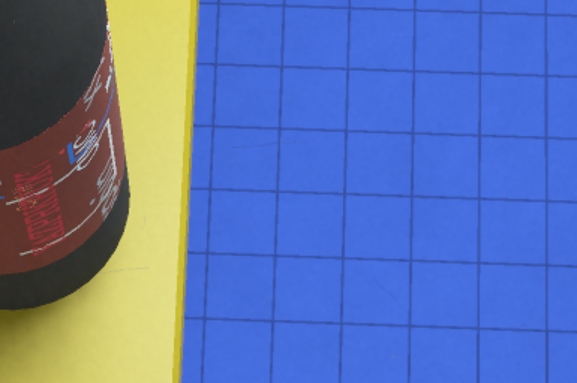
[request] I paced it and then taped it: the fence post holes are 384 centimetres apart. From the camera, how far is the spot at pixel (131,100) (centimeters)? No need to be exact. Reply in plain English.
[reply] It's 88 centimetres away.
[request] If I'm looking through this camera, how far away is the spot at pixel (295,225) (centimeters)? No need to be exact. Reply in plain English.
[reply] 186 centimetres or so.
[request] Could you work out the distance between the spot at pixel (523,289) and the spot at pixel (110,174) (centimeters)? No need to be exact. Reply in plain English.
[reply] Estimated: 108 centimetres.
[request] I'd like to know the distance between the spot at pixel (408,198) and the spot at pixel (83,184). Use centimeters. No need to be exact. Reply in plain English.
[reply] Estimated: 110 centimetres.
